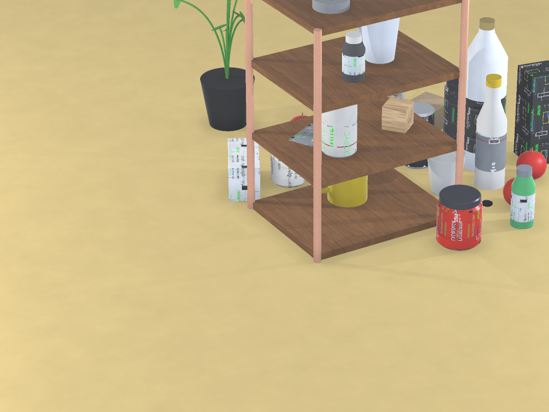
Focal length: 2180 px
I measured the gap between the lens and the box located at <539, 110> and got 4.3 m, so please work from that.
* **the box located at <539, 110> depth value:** 4.3 m
